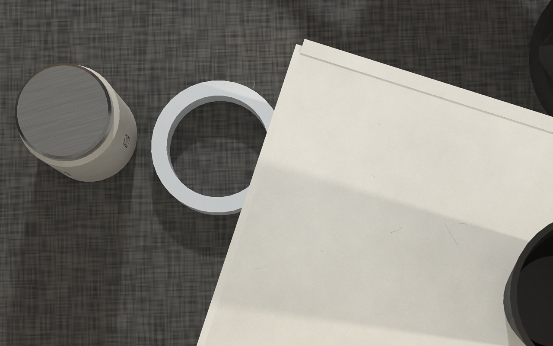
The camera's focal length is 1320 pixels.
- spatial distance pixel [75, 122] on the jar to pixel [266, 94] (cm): 17.5
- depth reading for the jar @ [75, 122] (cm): 89.1
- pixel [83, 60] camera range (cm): 101.5
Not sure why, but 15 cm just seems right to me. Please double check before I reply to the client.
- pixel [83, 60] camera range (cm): 101.5
